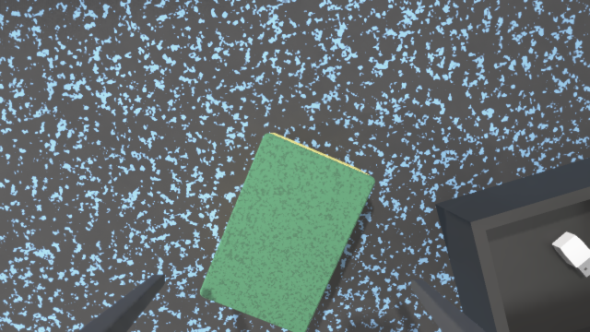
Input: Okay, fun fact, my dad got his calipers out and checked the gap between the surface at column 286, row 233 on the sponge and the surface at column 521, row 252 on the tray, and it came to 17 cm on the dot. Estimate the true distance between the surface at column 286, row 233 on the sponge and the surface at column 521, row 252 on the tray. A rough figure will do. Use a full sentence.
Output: The vector from the surface at column 286, row 233 on the sponge to the surface at column 521, row 252 on the tray has a length of 17 cm.
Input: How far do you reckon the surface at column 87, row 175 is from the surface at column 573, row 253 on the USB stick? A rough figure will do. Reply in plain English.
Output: Straight-line distance, the surface at column 573, row 253 on the USB stick to the surface at column 87, row 175: 33 cm.
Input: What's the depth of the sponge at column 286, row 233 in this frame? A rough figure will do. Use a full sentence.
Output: The scene depth at the sponge at column 286, row 233 is 16 cm.
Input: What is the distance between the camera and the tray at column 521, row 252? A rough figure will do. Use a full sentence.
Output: The depth of the tray at column 521, row 252 is 20 cm.
